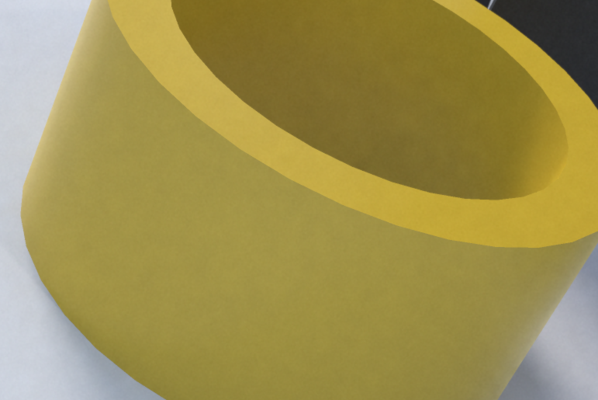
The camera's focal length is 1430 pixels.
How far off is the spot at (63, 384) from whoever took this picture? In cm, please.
22.8
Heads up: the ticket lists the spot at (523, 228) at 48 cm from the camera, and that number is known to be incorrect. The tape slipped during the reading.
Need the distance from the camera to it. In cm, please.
22.5
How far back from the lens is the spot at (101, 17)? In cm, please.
23.2
